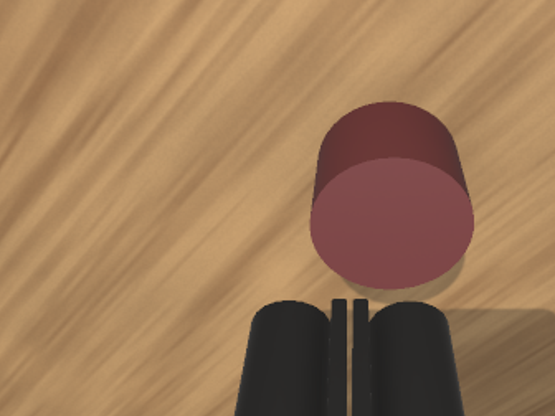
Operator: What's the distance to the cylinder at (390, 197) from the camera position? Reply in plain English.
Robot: The cylinder at (390, 197) is at a depth of 0.126 m.
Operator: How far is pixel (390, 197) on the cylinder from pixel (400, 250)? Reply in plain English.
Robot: Taking depth into account, pixel (390, 197) on the cylinder and pixel (400, 250) are 0.015 m apart.
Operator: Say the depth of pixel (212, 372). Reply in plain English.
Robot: The camera sees pixel (212, 372) at a depth of 0.208 m.
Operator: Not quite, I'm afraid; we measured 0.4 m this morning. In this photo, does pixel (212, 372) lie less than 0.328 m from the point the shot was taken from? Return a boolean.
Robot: false
